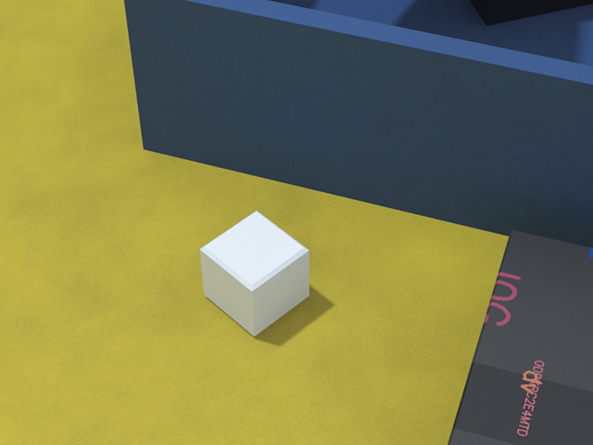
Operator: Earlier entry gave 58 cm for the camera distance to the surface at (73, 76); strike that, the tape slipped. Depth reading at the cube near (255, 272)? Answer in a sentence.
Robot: In camera coordinates, the cube near (255, 272) has a depth of 41 cm.
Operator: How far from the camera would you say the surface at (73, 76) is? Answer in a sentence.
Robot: The surface at (73, 76) is at a depth of 51.8 cm.
